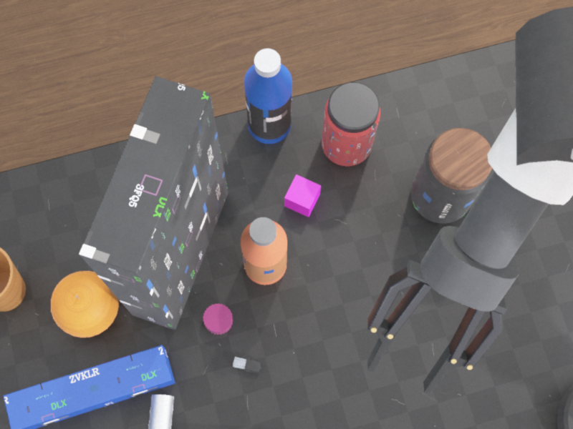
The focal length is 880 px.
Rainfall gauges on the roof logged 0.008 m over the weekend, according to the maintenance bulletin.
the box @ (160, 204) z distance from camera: 0.828 m
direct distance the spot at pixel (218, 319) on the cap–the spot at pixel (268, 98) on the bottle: 0.278 m
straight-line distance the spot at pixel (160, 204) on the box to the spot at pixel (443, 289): 0.287 m
